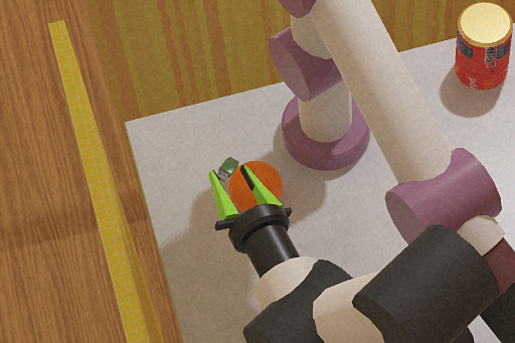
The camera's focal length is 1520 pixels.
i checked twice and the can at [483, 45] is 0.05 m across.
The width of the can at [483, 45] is 0.05 m.
